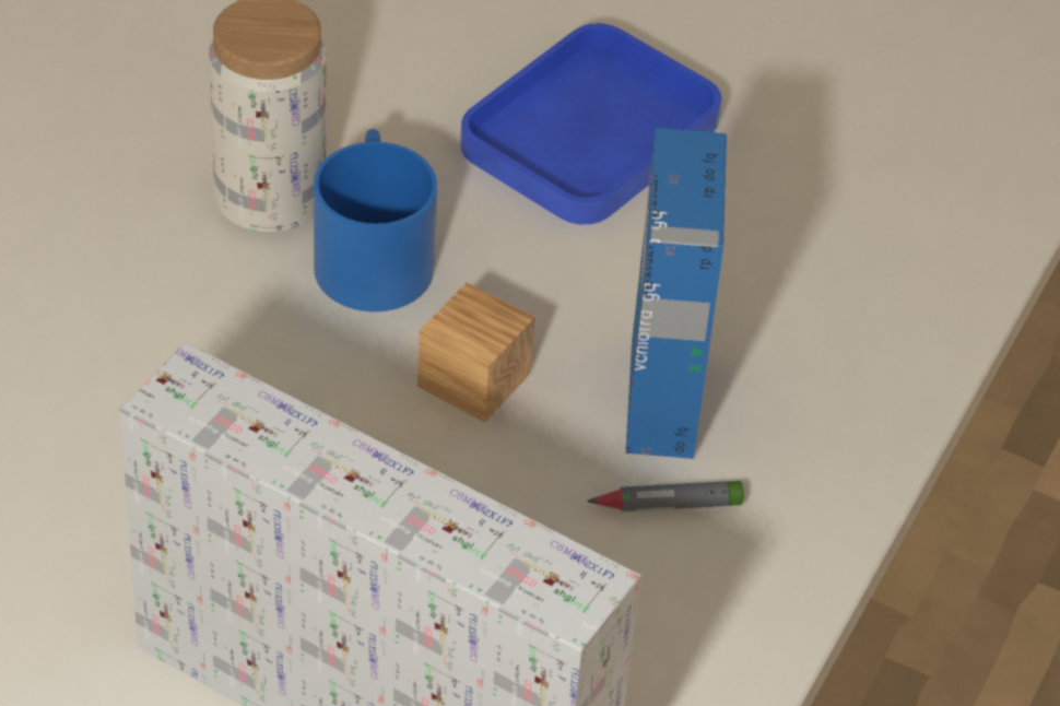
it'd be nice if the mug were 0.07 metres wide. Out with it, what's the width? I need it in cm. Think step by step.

Depth: about 187.8 cm
Opposite edges: (314, 220), (435, 220)
Size in pixels = 435 - 314 = 121 px
Focal length: about 2970 px
Physical size = depth * size in pixels / focal length = 187.8 * 121 / 2970 = 7.7 cm
